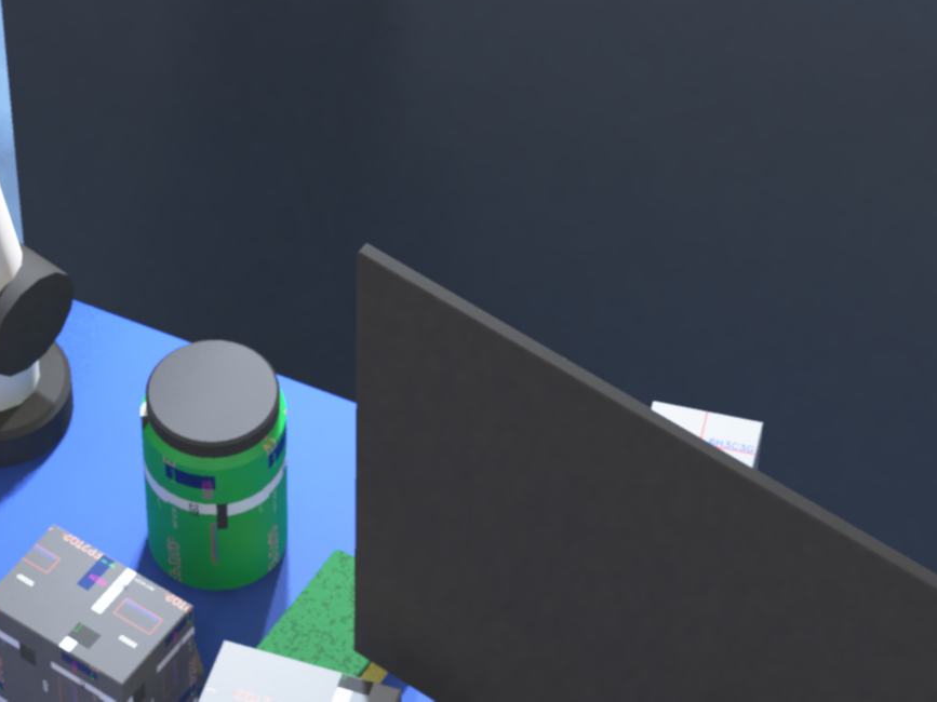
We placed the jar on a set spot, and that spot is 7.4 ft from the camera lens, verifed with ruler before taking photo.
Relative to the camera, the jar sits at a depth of 7.4 ft.
